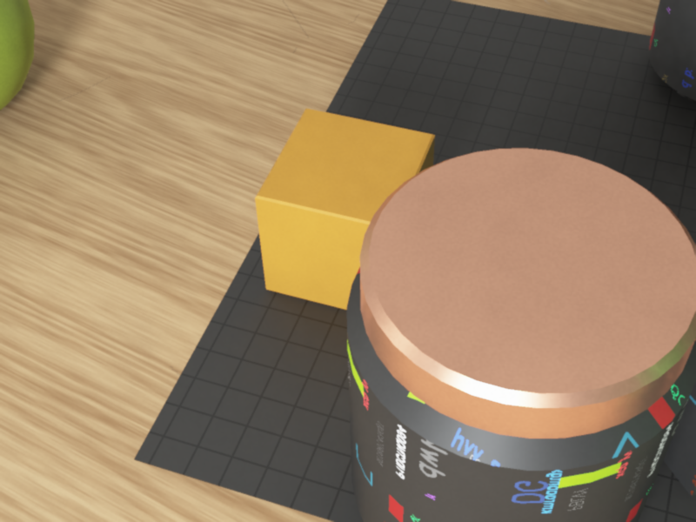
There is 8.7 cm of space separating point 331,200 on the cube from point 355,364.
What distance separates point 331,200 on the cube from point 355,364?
I'll go with the given 8.7 cm.

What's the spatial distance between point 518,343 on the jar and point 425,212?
4 cm

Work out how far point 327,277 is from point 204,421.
It comes to 5.9 cm.

